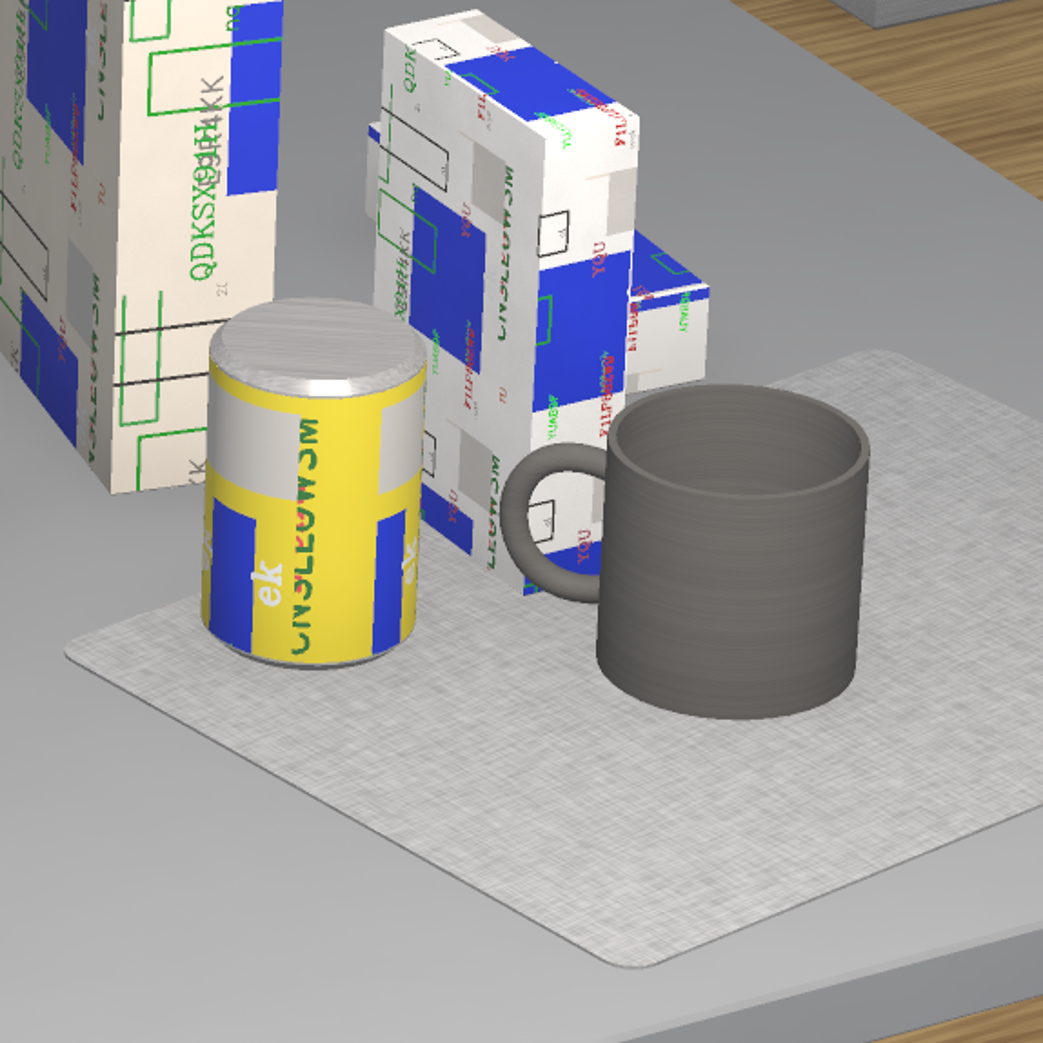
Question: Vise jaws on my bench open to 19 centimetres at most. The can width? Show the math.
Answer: Depth ≈ 314.8 cm
Opposite edges: (206, 480), (420, 488)
Span in the image = sqrt((420 - 206)^2 + (488 - 480)^2) = 214 px
Focal length ≈ 9250 px
Real span = depth * span in the image / focal length = 314.8 * 214 / 9250 = 7.3 cm
